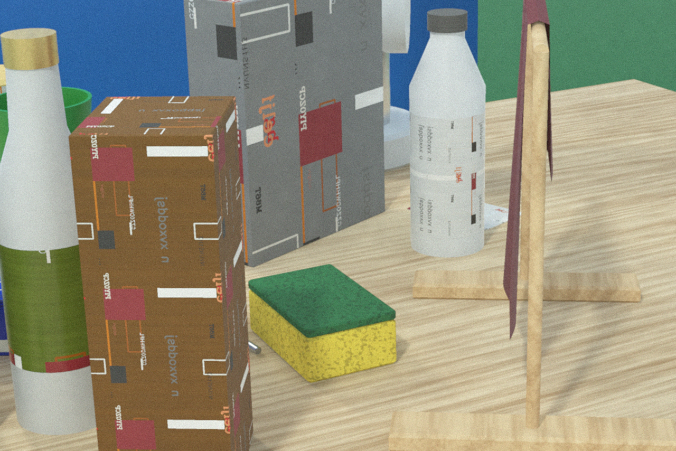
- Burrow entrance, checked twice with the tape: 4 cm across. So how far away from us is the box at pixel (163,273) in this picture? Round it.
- ~67 cm
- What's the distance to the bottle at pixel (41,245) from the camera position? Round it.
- ~75 cm
